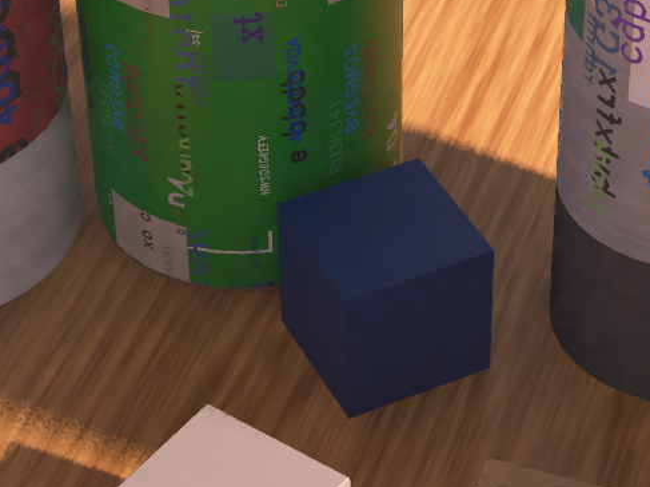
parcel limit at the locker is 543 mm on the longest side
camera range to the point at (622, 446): 518 mm
